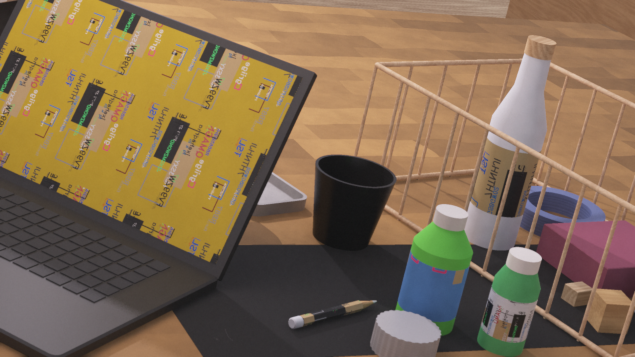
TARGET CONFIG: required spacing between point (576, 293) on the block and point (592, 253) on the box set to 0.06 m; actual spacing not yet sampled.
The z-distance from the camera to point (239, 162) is 1.31 m.
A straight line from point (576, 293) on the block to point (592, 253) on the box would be 0.07 m long.
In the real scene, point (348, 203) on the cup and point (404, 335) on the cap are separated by 0.21 m, point to point.
